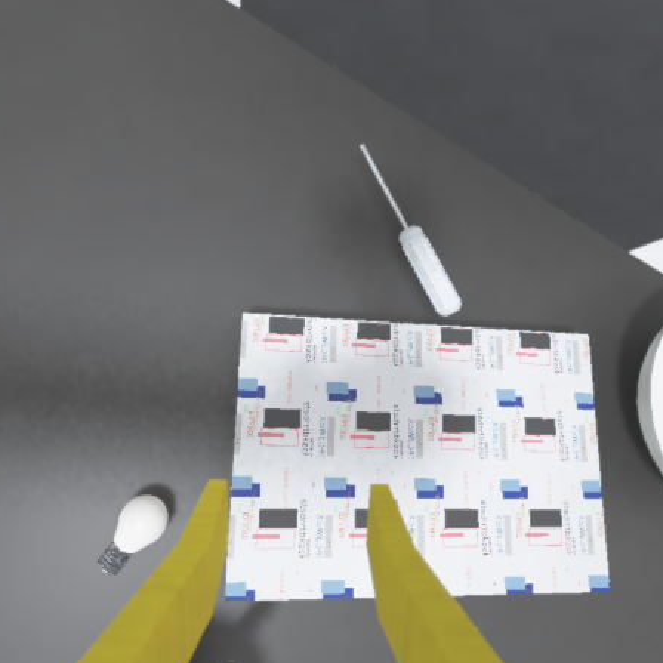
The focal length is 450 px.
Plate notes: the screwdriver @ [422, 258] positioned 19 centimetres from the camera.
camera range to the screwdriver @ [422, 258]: 19 centimetres
